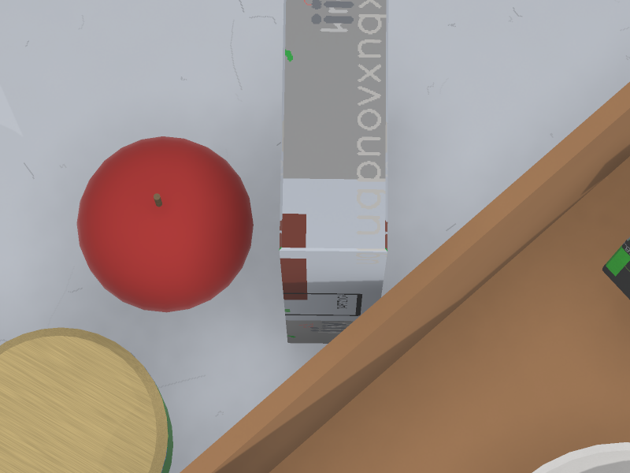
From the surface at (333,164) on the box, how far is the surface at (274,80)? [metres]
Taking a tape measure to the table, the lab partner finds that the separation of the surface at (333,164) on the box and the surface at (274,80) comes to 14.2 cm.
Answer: 0.142 meters
